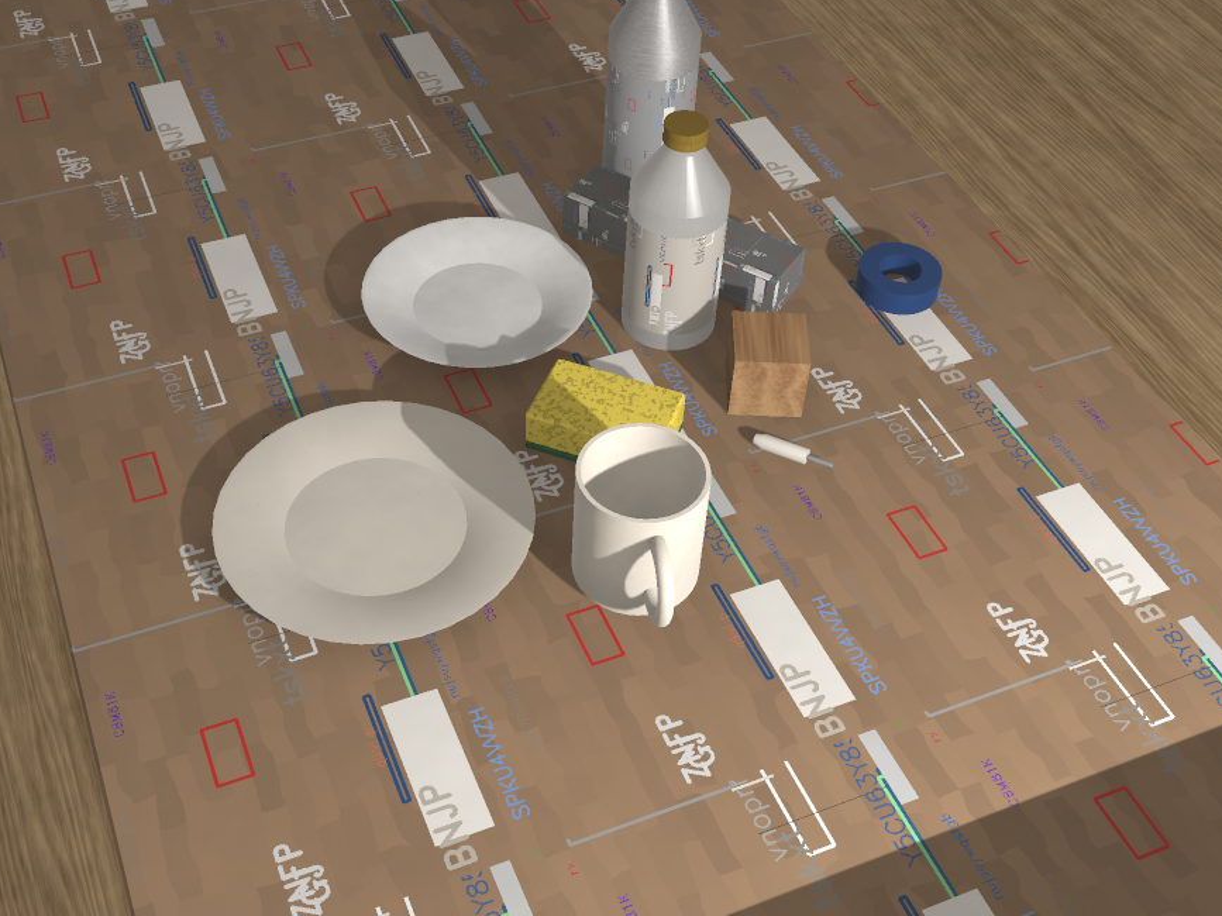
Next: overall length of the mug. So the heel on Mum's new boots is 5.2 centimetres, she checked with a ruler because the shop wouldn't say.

11.6 centimetres

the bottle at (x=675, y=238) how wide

6.6 centimetres

